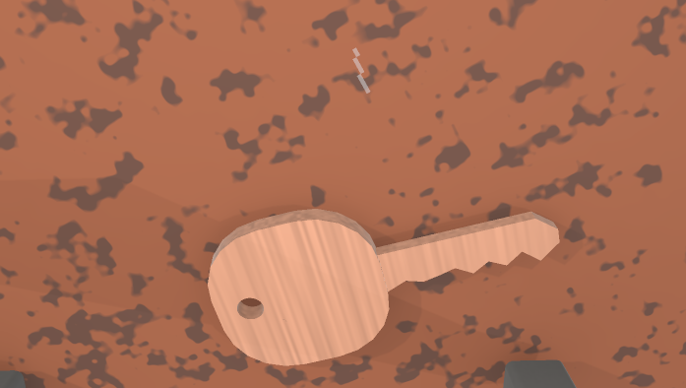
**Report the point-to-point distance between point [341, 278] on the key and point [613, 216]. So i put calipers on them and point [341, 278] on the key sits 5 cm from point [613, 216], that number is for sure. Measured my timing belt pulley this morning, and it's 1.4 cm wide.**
5 cm

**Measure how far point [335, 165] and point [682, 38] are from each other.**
5.8 cm

